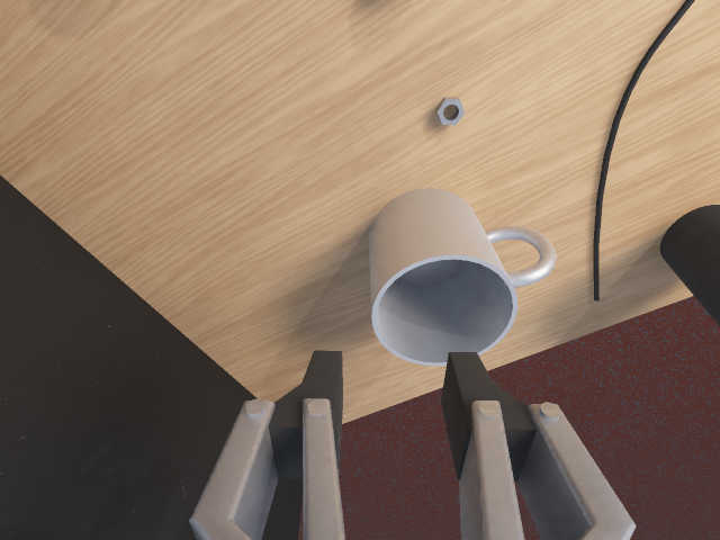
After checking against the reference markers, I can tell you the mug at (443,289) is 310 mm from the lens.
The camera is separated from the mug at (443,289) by 310 mm.
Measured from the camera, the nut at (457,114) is 246 mm away.
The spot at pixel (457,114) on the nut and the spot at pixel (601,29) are 89 mm apart.
